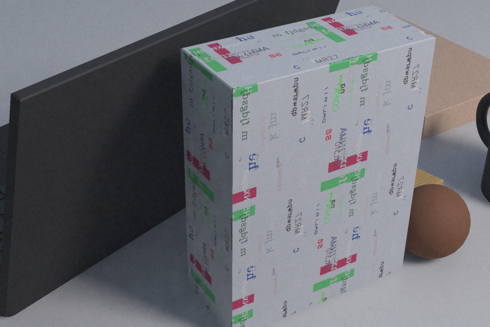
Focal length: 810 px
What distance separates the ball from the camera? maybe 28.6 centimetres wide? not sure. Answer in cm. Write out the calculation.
Physical size ≈ 4.6 cm
Opposite edges: (409, 217), (470, 226)
Apparent size = √((470 − 409)² + (226 − 217)²) = 62 px
Depth = focal length × physical size ÷ apparent size = 810 × 4.6 ÷ 62 = 60.1 cm
